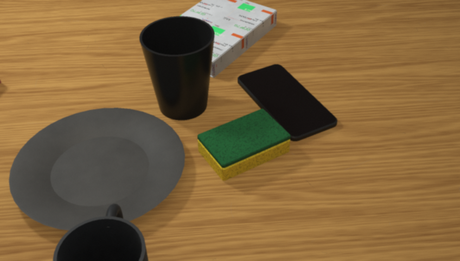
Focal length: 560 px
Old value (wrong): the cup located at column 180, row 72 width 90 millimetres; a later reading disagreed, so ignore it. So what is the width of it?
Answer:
78 millimetres
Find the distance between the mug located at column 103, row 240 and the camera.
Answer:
518 millimetres
